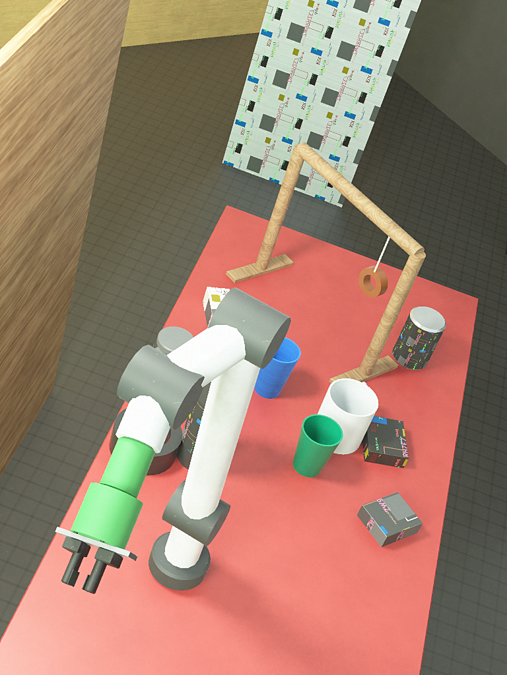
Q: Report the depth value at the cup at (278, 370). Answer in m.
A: 1.964 m
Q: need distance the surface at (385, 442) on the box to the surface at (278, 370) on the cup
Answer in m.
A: 0.232 m
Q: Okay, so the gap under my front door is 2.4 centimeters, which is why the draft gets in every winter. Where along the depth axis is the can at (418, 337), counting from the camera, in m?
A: 2.132 m
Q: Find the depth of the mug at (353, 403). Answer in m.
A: 2 m
